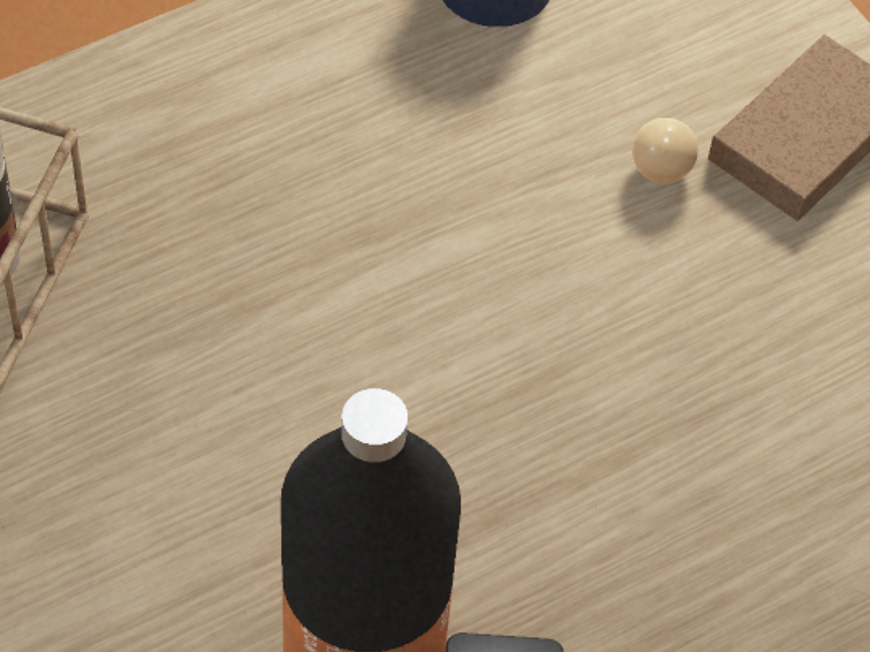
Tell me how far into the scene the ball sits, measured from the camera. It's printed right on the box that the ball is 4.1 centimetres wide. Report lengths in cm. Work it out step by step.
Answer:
True span ≈ 4.1 cm (as stated)
Opposite edges: (633, 151), (697, 151)
Span in the image = 697 - 633 = 64 px
Focal length ≈ 2330 px
Depth = focal length · true span / span in the image = 2330 · 4.1 / 64 = 149.3 cm
